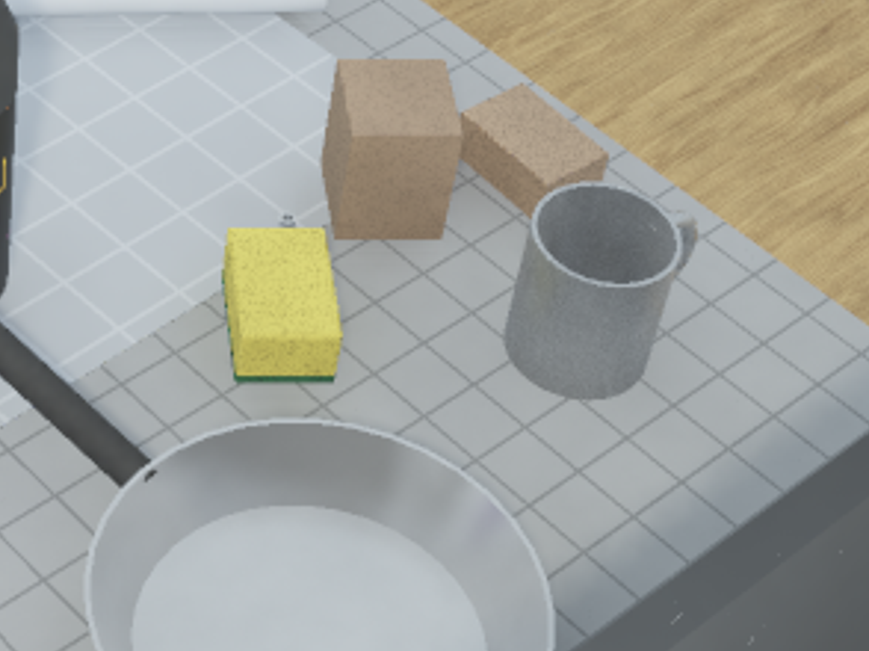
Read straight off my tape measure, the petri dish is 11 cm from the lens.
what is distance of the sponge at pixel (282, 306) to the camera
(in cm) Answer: 142 cm
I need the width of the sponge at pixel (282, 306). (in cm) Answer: 6 cm
